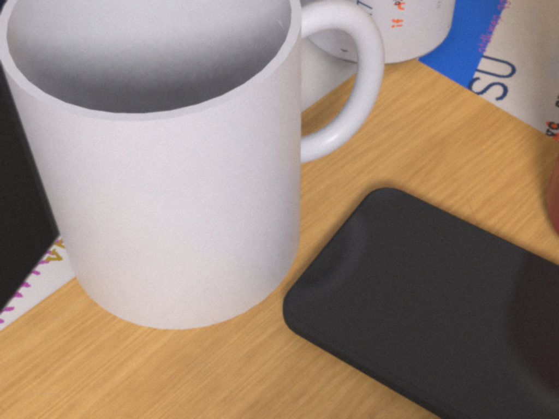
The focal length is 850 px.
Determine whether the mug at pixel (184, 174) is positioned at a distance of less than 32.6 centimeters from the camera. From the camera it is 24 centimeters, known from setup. Yep.
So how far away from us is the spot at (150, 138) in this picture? 22.7 centimeters.
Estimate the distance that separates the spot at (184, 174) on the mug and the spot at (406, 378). 10.1 centimeters.
